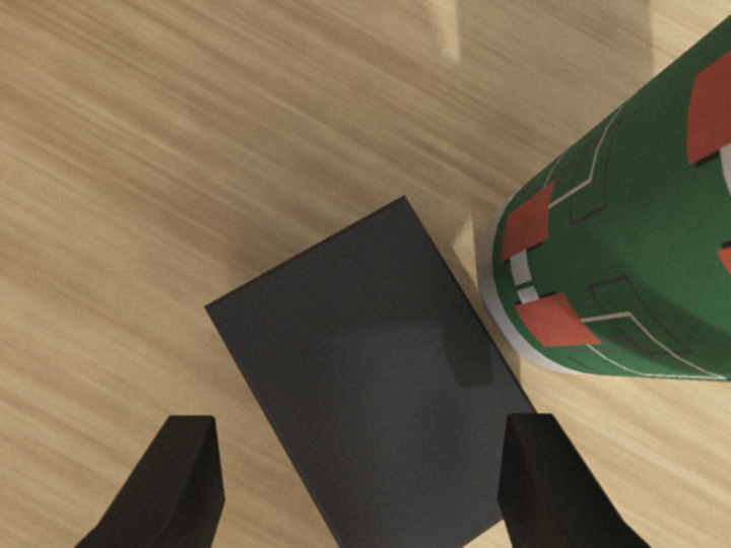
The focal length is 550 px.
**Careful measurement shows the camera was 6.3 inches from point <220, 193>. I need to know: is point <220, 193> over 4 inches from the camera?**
Yes

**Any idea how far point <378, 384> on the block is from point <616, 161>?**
Roughly 2.7 inches

